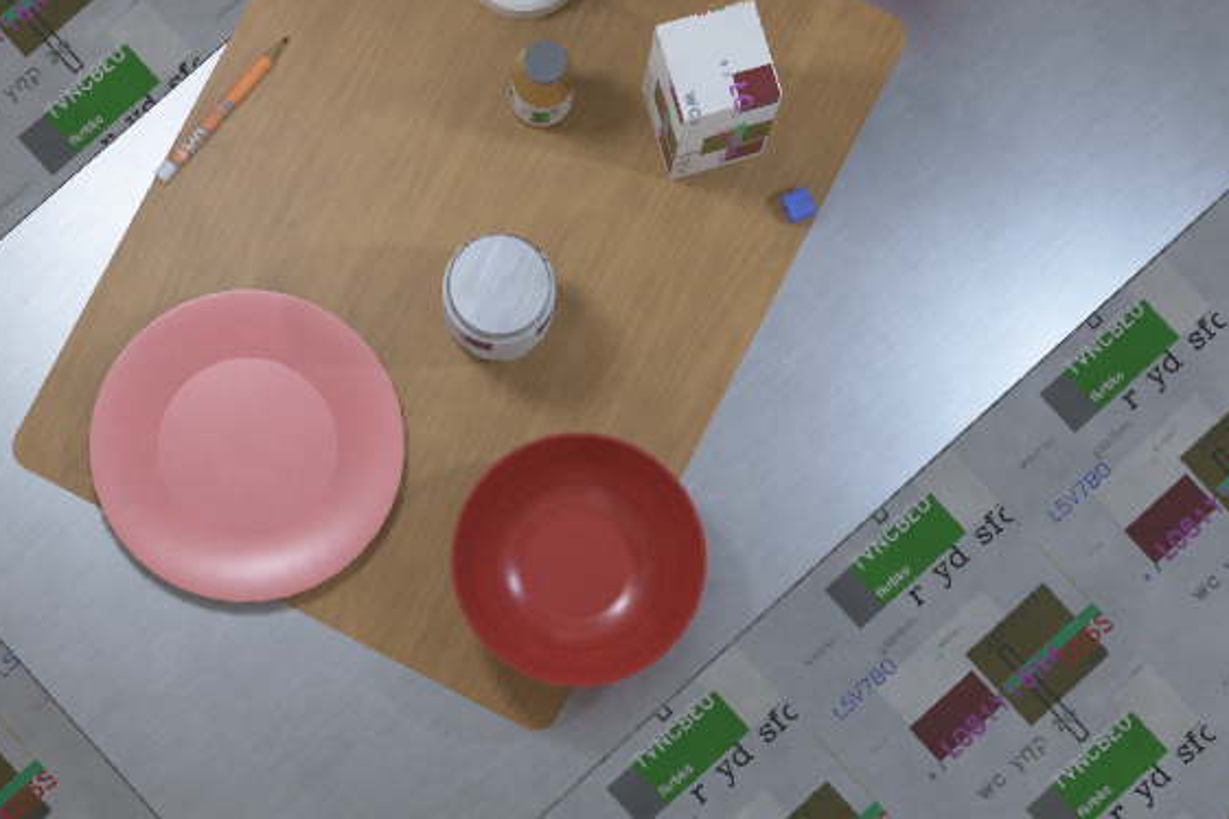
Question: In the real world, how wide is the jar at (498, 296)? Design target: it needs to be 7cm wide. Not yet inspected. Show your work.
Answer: Depth ≈ 334.6 cm
Edge pixels: (443, 296), (553, 296)
Apparent span = 553 − 443 = 110 px
Focal length ≈ 4730 px
Actual span = depth × apparent span / focal length = 334.6 × 110 / 4730 = 7.8 cm
